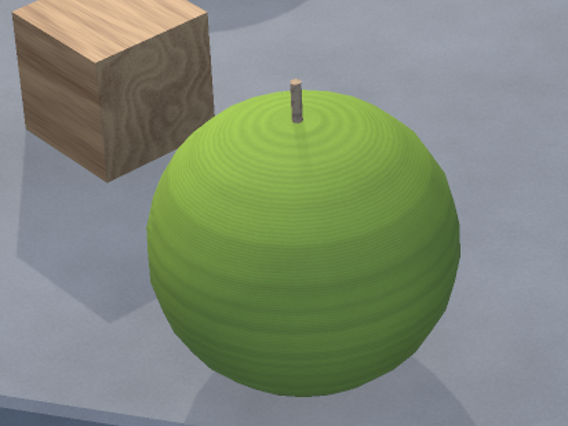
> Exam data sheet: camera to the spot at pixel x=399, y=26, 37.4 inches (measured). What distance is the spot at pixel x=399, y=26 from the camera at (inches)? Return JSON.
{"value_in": 37.4}
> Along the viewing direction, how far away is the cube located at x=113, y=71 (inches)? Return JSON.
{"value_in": 33.4}
